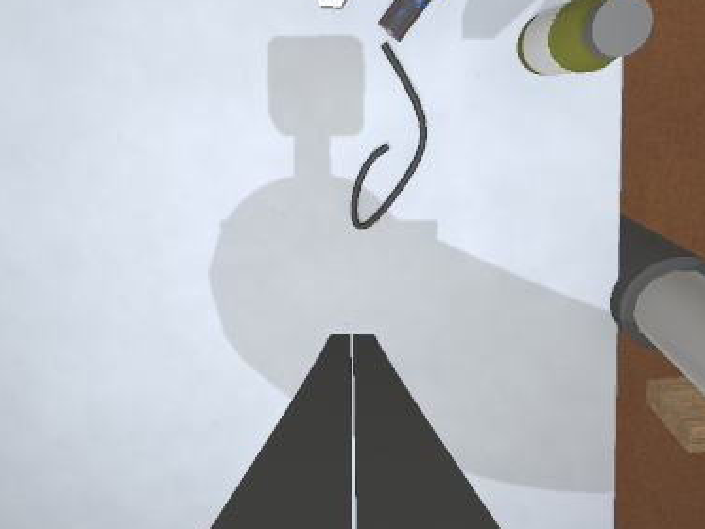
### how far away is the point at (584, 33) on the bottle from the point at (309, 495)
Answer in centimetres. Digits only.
26.5

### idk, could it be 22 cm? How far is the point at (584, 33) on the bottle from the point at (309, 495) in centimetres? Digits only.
26.5

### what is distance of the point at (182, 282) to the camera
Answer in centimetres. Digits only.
43.2

